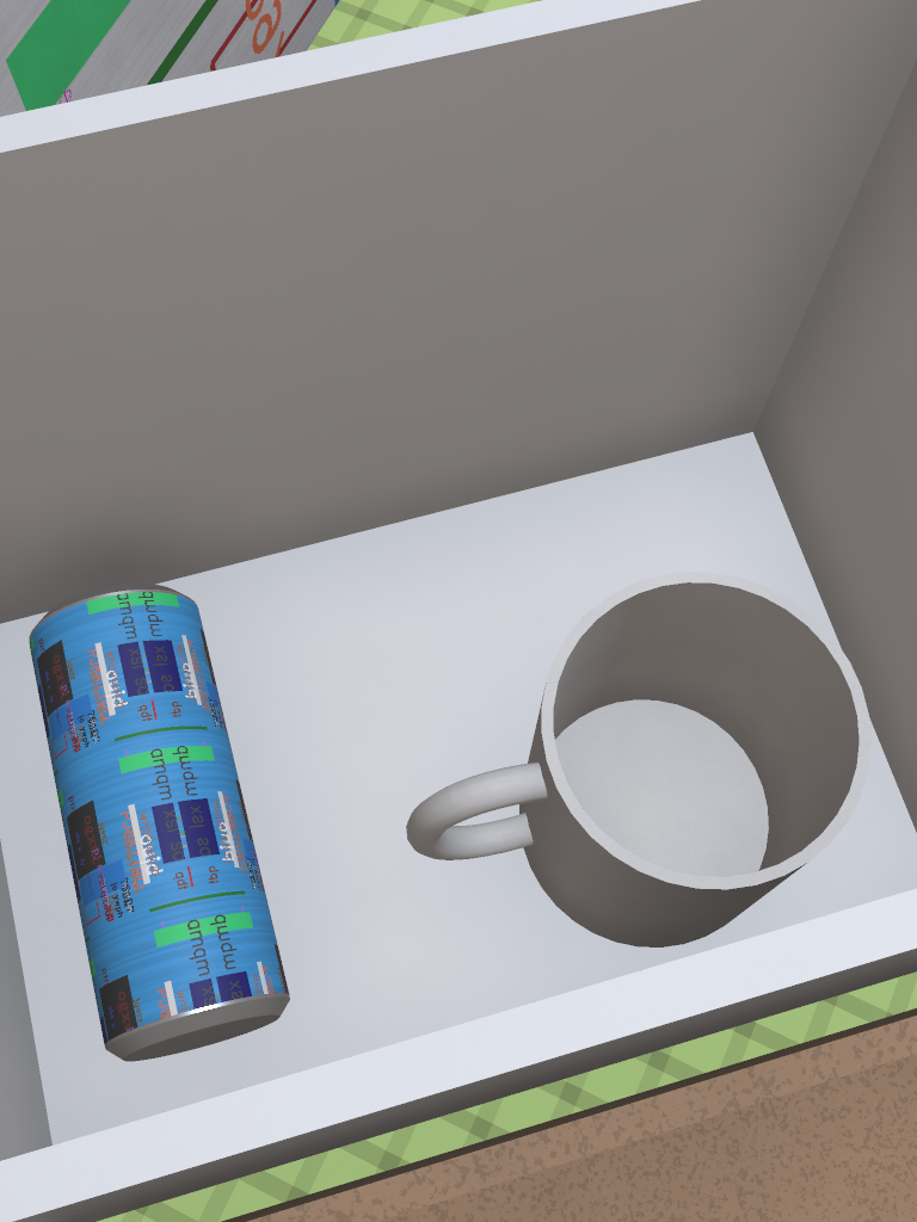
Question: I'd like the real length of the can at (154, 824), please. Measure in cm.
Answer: 14 cm

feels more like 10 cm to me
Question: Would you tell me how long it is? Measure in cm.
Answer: 14 cm

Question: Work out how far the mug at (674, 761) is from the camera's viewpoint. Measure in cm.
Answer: 45 cm

